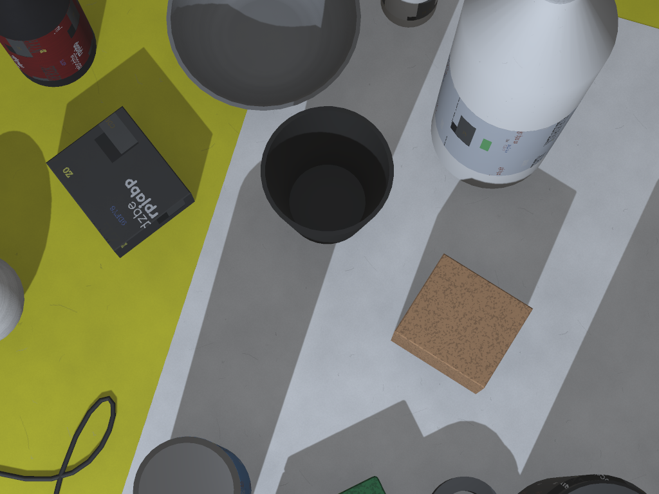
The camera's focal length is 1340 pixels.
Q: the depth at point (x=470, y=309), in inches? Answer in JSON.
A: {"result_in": 35.5}
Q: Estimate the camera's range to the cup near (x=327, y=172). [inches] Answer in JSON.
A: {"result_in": 38.2}
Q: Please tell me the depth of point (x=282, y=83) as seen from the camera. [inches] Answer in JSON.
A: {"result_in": 38.6}
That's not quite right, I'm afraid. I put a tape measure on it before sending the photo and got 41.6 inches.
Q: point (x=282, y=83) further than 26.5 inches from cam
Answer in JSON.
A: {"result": true}
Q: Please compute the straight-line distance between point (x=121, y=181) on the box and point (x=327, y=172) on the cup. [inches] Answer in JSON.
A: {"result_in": 6.3}
